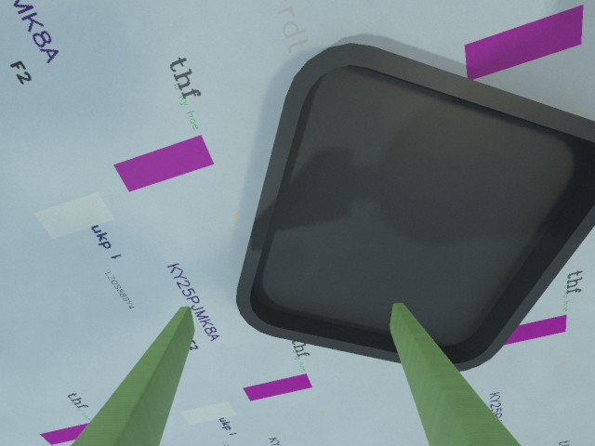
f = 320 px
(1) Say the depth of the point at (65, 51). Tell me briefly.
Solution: Approximately 130 millimetres.
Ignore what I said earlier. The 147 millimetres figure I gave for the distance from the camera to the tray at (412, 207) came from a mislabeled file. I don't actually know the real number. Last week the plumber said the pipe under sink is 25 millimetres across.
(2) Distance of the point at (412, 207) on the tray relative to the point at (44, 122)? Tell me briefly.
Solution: Looks like 173 millimetres.
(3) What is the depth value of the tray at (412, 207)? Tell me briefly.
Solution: About 157 millimetres.
